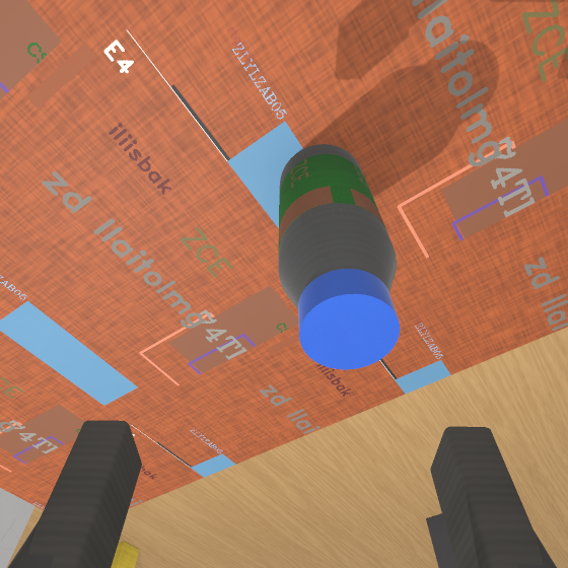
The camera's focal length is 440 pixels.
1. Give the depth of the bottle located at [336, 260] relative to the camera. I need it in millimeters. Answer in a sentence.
Measured from the camera, the bottle located at [336, 260] is 137 mm away.
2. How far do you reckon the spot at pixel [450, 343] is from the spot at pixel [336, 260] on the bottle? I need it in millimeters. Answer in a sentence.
The vector from the spot at pixel [336, 260] on the bottle to the spot at pixel [450, 343] has a length of 183 mm.
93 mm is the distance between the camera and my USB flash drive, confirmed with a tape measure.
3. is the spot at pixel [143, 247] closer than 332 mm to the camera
Yes
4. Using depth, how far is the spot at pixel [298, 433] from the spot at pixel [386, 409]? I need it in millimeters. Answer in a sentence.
The vector from the spot at pixel [298, 433] to the spot at pixel [386, 409] has a length of 1071 mm.
